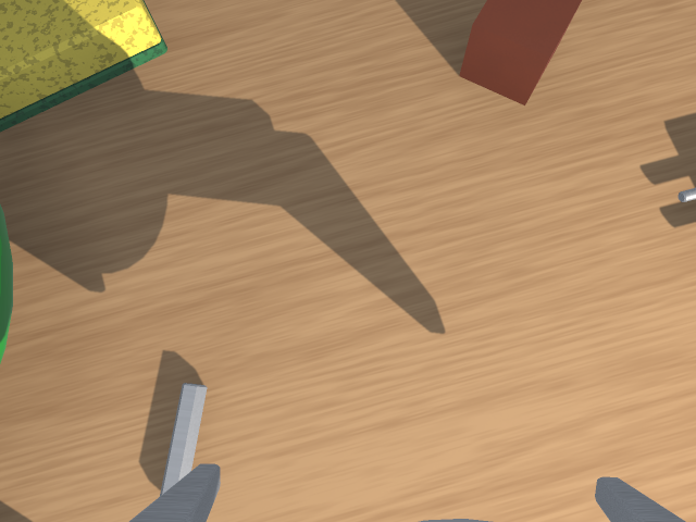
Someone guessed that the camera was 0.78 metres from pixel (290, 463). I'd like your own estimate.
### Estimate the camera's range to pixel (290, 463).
0.179 metres.

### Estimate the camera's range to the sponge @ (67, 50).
0.203 metres.

